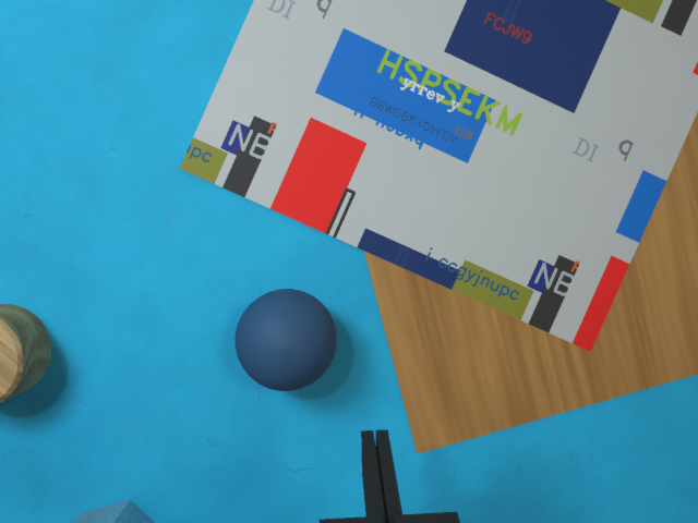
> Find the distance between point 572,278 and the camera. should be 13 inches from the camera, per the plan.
about 10.1 inches
